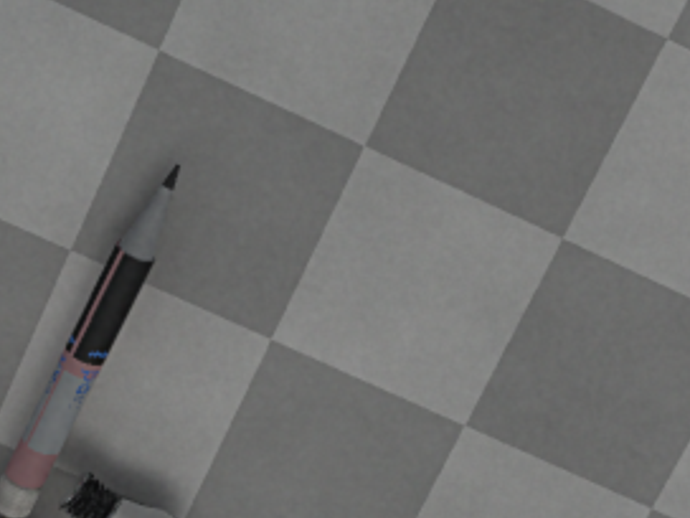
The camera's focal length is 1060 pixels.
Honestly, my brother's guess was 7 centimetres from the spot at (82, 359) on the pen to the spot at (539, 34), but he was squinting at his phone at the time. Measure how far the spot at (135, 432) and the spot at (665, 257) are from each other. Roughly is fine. 15 centimetres
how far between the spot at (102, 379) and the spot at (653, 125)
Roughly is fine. 16 centimetres
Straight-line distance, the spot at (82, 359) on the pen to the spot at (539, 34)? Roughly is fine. 14 centimetres
